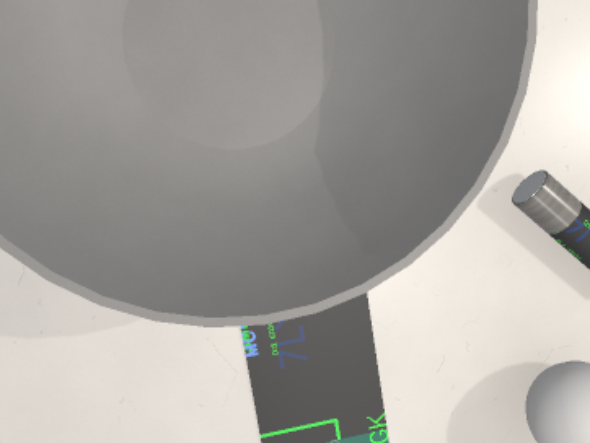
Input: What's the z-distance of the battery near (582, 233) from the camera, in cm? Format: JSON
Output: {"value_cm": 22}
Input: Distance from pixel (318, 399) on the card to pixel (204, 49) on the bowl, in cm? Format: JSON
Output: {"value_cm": 15}
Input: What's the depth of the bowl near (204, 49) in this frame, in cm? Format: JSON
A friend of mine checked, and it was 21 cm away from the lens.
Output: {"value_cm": 21}
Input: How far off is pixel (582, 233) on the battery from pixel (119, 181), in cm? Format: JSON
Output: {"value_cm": 18}
